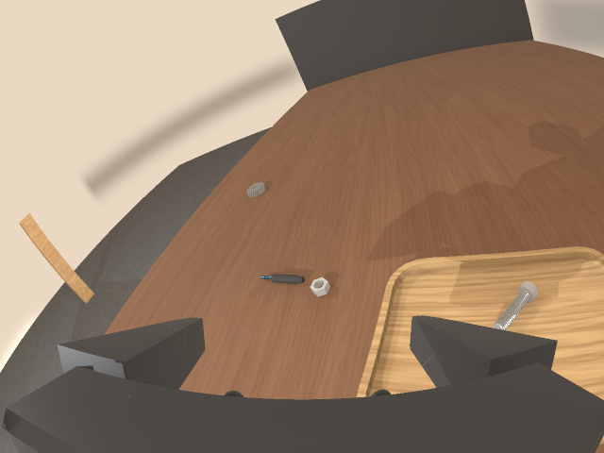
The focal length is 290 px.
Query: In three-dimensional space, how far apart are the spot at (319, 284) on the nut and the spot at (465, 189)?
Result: 16.7 cm.
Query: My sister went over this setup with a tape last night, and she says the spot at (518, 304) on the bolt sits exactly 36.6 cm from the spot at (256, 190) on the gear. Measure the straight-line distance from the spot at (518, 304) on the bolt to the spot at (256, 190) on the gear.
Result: 36.6 cm.
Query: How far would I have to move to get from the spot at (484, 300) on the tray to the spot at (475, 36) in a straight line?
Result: 124.9 cm.
